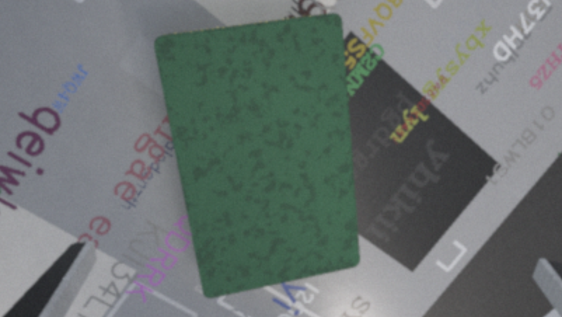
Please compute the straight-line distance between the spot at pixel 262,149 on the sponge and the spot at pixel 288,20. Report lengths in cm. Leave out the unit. 5.1
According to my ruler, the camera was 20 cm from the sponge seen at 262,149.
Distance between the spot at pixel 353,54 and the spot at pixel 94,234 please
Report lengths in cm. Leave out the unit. 14.6
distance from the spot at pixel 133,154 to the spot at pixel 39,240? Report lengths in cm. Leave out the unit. 5.8
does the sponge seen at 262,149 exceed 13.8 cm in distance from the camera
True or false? true
